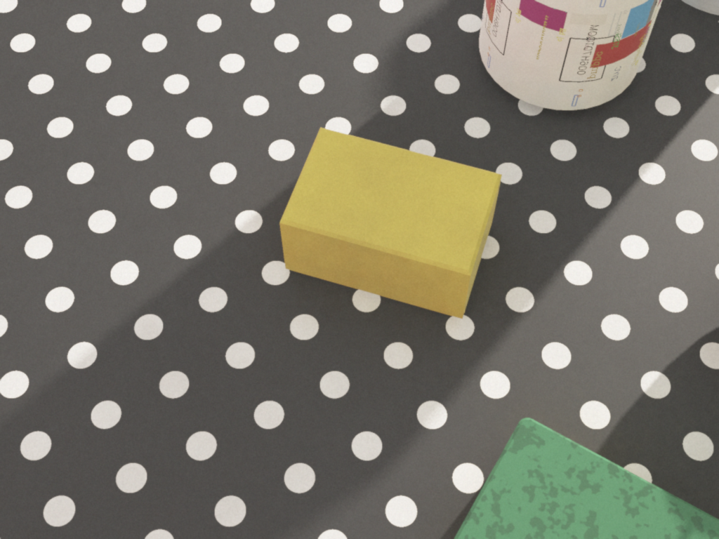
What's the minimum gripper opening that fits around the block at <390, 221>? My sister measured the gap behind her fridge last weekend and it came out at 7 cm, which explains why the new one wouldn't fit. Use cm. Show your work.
Distance from the camera ≈ 34.5 cm
Edges: (293, 193), (483, 247)
Size in pixels = √((483 - 293)² + (247 - 193)²) = 198 px
Focal length ≈ 1030 px
Actual size = distance from the camera · size in pixels / focal length = 34.5 · 198 / 1030 = 6.6 cm
